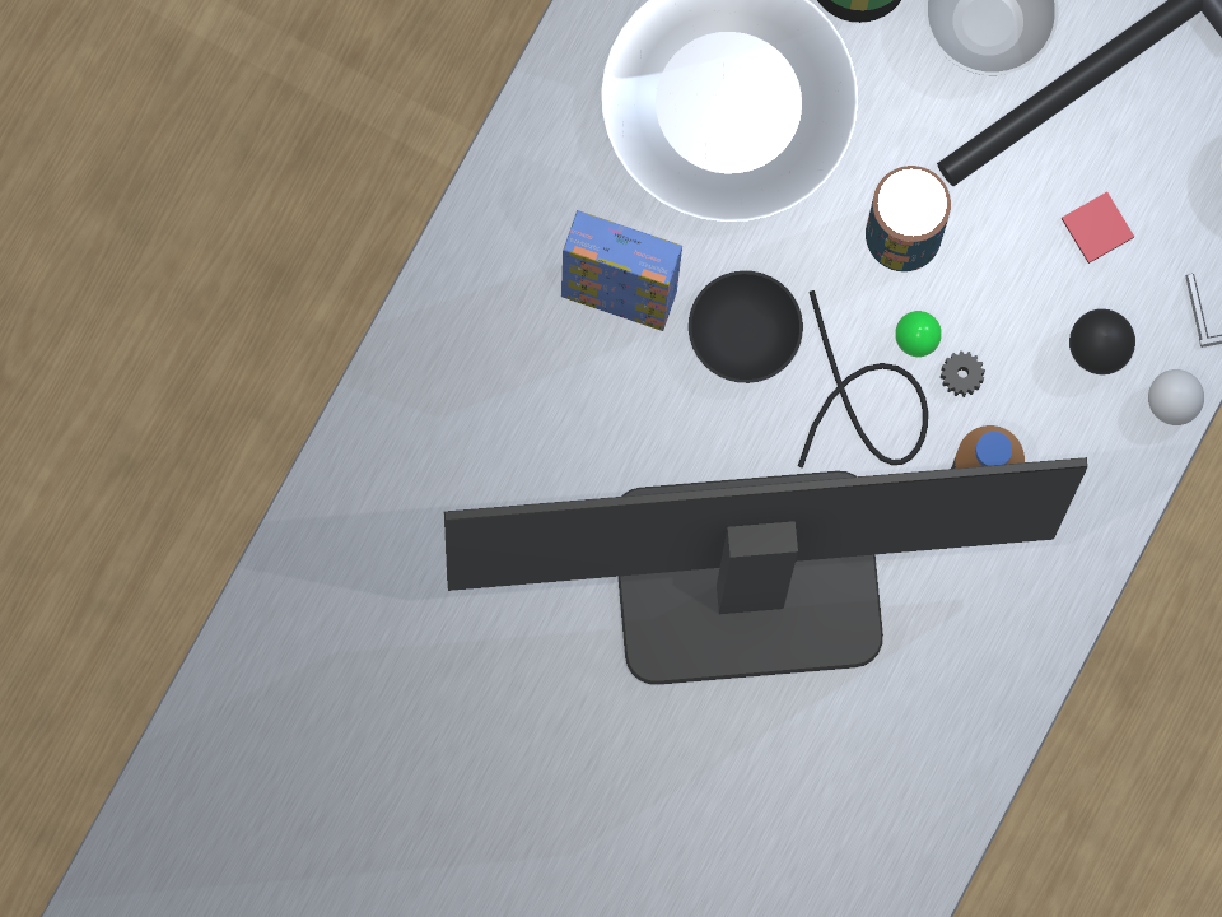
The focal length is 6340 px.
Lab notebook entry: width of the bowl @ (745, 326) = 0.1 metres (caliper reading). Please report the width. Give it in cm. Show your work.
Physical span = 10.0 cm (as stated)
Answer: 10.0 cm
